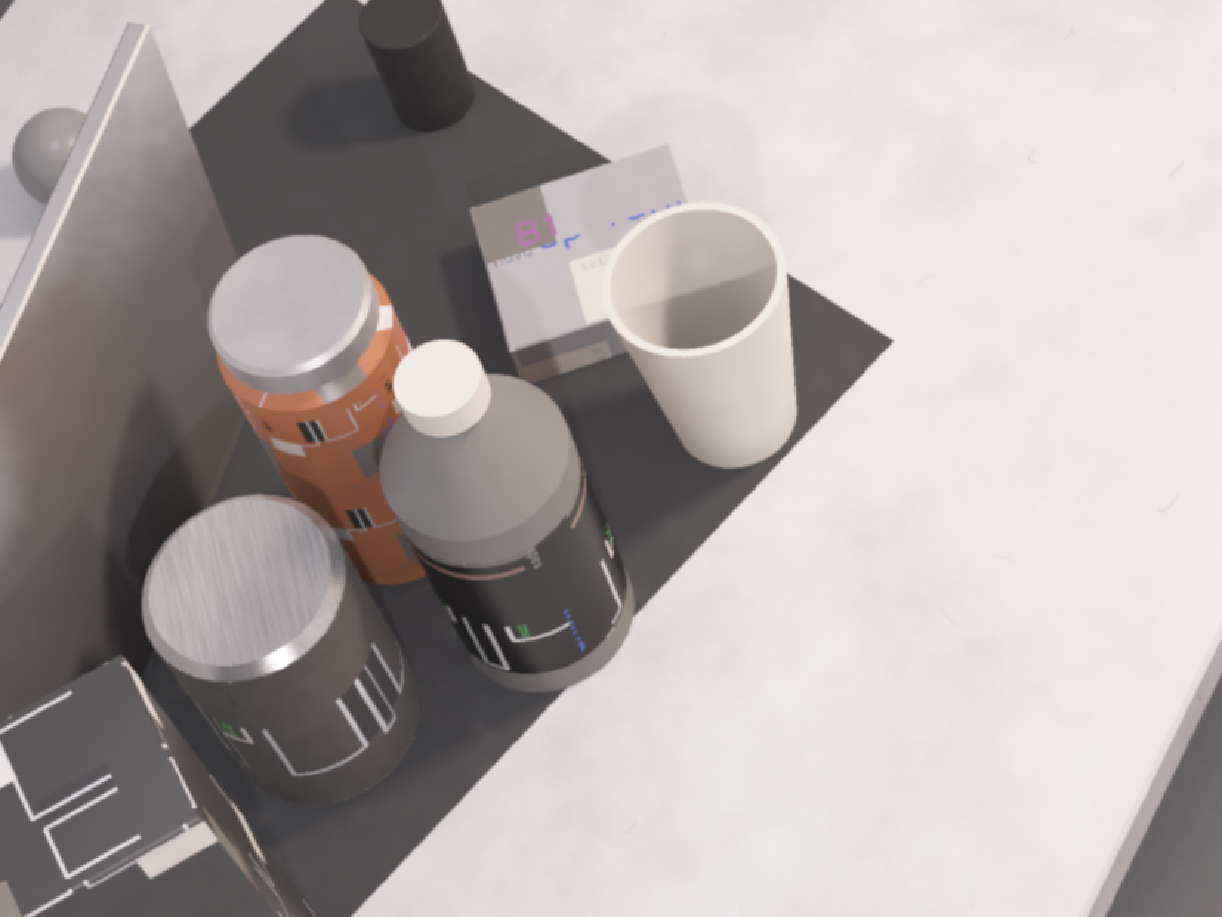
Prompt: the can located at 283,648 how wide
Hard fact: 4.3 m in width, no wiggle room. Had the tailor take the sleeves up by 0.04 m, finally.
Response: That 4.3 m doesn't fit this picture. I'd estimate 0.07 m.

